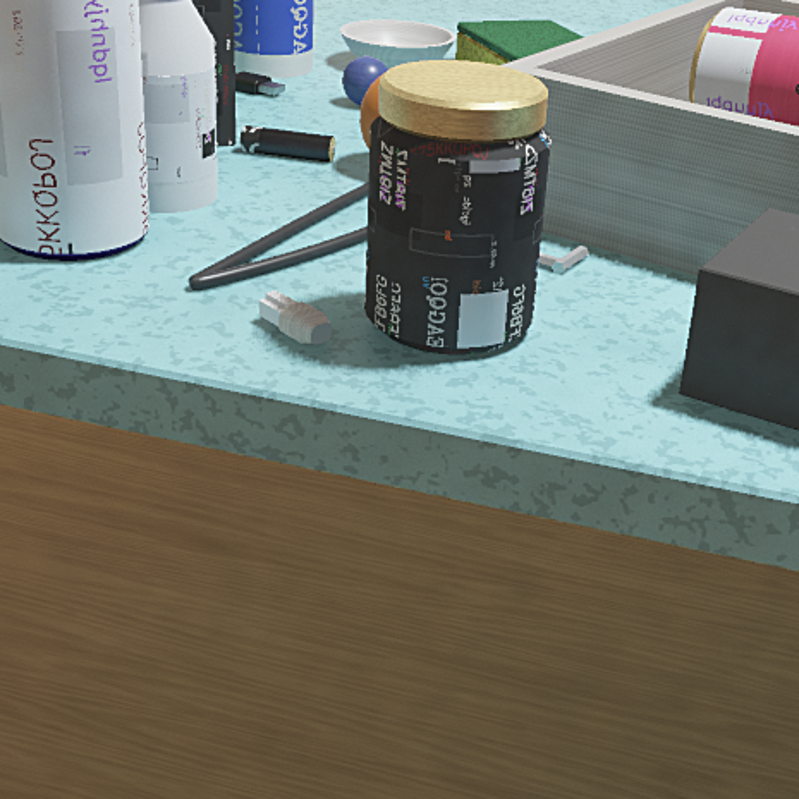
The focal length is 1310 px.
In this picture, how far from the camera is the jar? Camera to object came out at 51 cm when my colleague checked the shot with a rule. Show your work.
Distance = 51.0 cm (given)
There's nothing to calculate: the depth is 51.0 cm.
